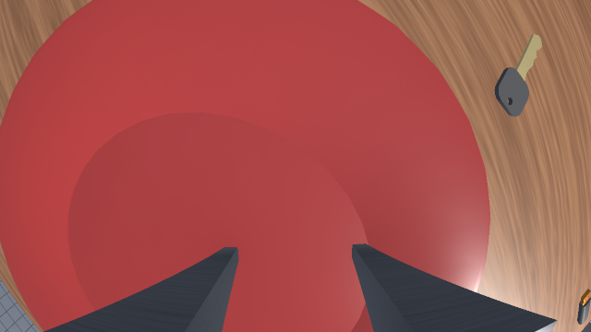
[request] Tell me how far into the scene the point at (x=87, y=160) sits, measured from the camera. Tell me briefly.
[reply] Depth: 98 mm.
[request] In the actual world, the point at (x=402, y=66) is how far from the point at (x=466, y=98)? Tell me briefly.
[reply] Roughly 43 mm in a straight line.
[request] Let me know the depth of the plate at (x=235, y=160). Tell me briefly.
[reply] 102 mm, roughly.
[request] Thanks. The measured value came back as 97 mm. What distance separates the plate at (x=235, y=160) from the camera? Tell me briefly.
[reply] 97 mm, going by the figure you gave.
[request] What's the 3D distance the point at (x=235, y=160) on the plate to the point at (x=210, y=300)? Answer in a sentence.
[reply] It comes to 50 mm.
